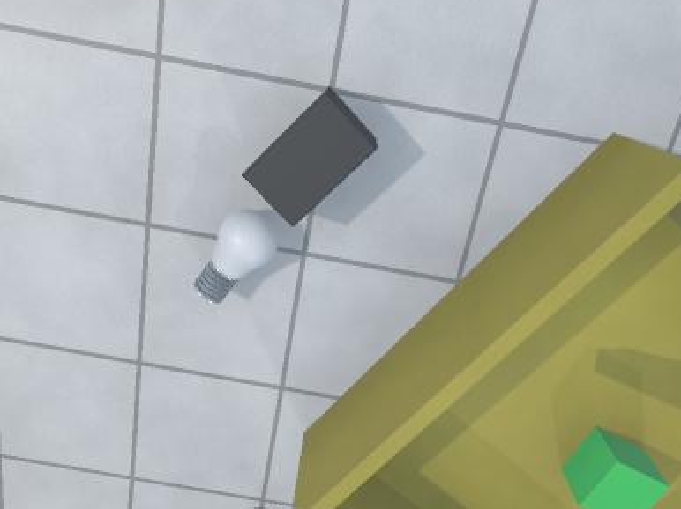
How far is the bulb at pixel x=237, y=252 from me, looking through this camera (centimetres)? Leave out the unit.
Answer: 20.6
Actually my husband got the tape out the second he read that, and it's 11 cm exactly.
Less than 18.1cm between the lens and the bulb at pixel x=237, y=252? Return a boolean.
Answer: True
